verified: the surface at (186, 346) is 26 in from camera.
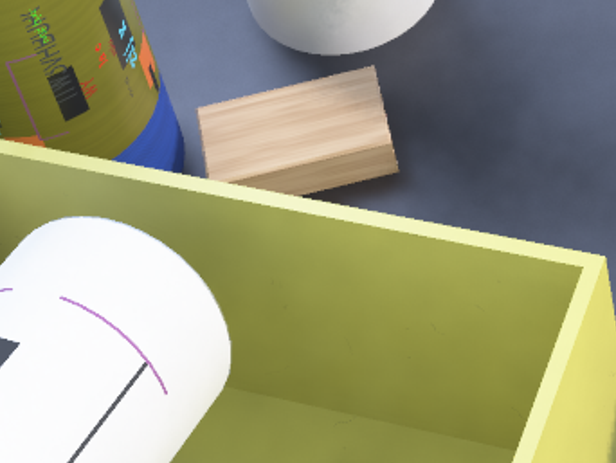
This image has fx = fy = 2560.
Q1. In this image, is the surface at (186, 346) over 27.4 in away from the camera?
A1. no

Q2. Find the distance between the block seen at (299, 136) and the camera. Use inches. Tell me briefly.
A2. The block seen at (299, 136) is at a depth of 32.4 in.

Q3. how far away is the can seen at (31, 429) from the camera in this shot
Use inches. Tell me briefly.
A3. In camera coordinates, the can seen at (31, 429) has a depth of 24.2 in.

